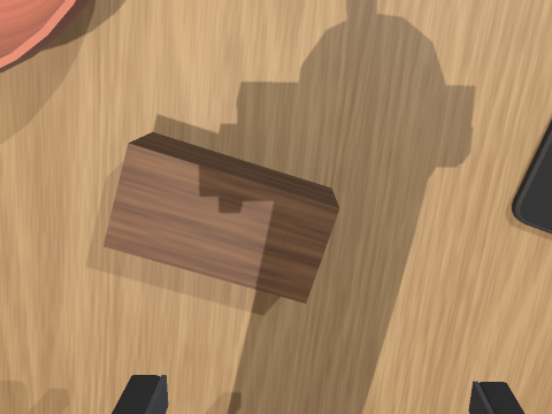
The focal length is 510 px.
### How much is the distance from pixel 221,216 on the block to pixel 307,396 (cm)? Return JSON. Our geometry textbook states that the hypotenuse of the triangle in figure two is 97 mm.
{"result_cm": 14.9}

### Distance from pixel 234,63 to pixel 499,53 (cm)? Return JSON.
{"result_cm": 14.6}

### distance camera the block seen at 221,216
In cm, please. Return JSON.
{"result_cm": 25.4}

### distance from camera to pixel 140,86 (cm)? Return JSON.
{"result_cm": 28.3}

